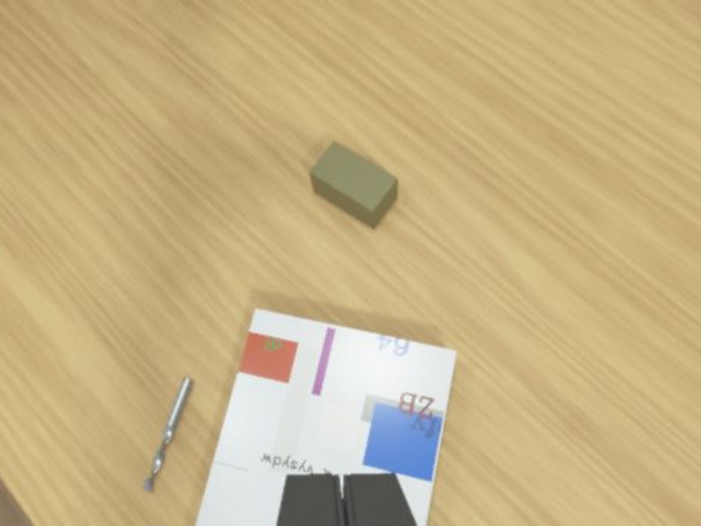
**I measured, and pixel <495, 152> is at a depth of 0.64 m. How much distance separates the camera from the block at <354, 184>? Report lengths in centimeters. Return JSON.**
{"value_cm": 59}

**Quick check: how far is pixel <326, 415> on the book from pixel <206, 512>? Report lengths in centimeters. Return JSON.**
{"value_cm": 11.7}

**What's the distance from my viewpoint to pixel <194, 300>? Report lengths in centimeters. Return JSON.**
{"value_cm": 60.6}

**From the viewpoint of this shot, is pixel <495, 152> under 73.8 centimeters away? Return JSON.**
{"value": true}

